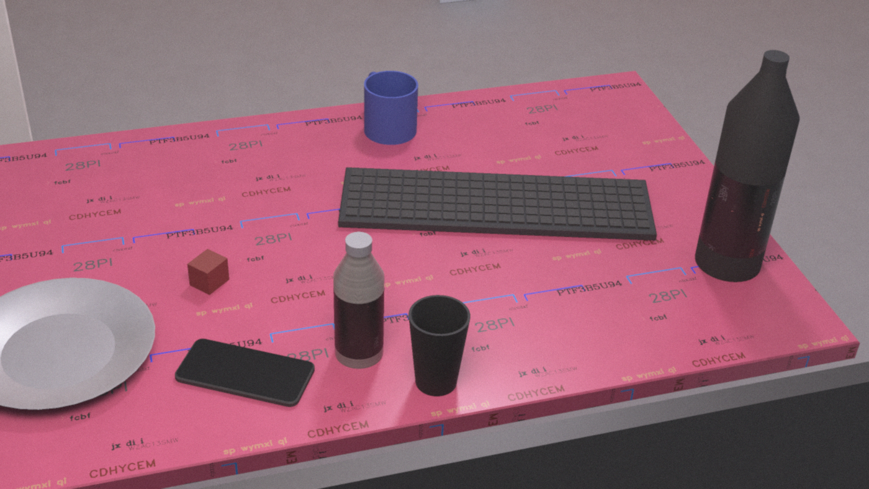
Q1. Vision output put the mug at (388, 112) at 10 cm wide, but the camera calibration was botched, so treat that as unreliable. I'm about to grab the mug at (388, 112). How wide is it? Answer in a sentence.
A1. The width across the mug at (388, 112) works out to 8 cm.

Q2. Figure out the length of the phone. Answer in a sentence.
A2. The longest visible dimension of the phone is 15 cm.

